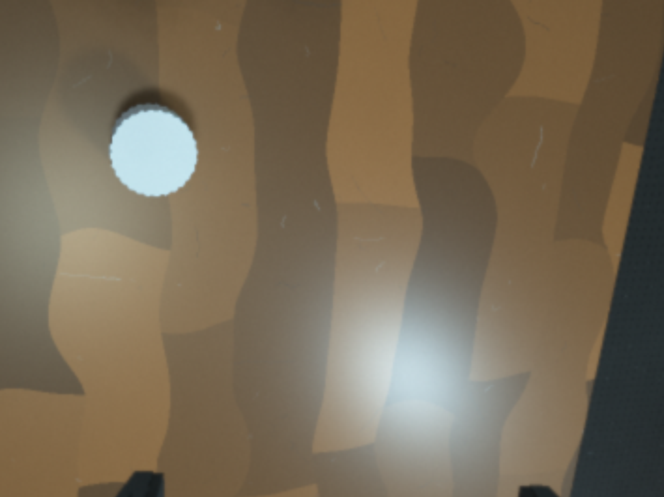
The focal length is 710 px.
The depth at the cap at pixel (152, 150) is 31.2 cm.
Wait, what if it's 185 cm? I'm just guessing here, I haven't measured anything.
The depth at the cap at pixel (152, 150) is 31.2 cm.
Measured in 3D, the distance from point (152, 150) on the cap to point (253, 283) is 9.5 cm.
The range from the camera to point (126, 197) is 34.1 cm.
